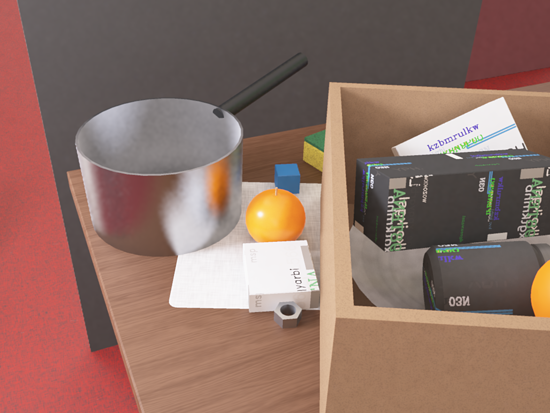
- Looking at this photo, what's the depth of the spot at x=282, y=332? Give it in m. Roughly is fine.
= 0.64
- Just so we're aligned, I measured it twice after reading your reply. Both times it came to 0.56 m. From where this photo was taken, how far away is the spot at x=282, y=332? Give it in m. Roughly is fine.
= 0.56
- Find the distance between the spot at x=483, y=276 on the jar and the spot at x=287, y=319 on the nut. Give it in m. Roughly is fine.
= 0.18
